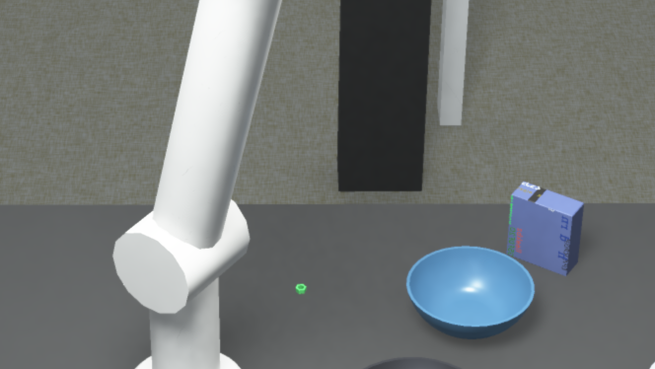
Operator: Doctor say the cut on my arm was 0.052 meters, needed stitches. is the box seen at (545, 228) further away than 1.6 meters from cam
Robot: yep
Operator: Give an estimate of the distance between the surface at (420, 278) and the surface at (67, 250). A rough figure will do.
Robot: 0.4 meters
